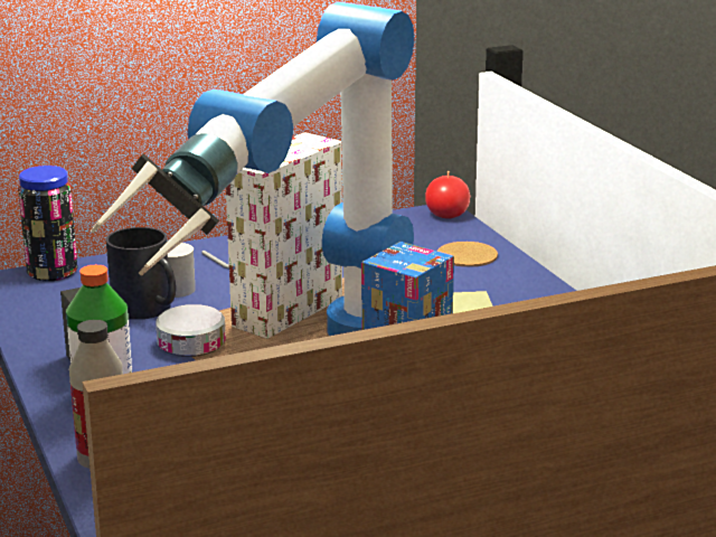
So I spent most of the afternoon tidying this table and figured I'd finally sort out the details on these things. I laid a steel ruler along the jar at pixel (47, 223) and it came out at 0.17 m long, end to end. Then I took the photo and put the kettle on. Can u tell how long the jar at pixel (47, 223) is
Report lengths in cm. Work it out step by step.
Actual size ≈ 17.0 cm (as stated)
Answer: 17.0 cm
